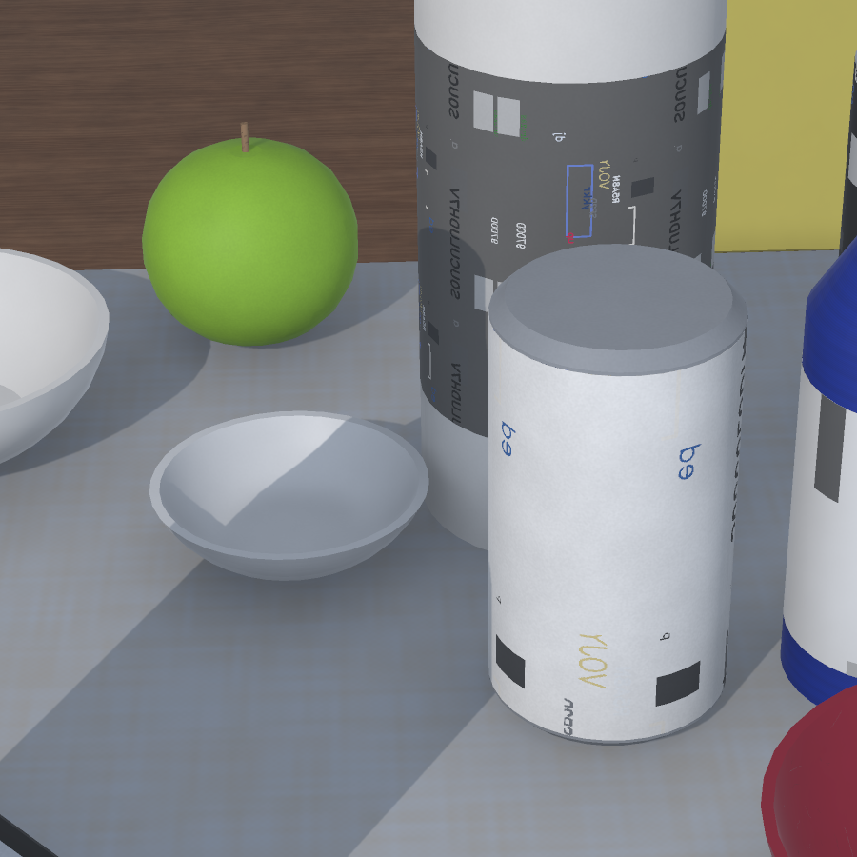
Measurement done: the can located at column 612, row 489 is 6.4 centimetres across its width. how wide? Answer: 6.4 centimetres
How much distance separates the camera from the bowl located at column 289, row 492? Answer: 76.7 centimetres
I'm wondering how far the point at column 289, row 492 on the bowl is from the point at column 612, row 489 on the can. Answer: 17.4 centimetres
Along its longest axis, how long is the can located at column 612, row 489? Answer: 13.3 centimetres
